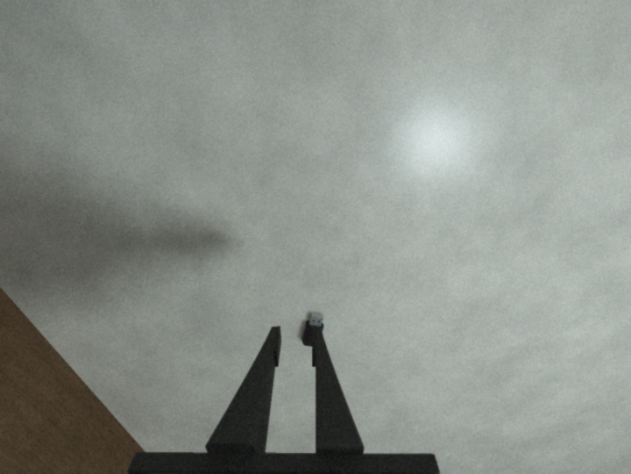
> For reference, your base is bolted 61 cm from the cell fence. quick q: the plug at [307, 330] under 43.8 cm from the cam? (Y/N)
Y.
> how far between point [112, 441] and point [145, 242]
64.1 cm.
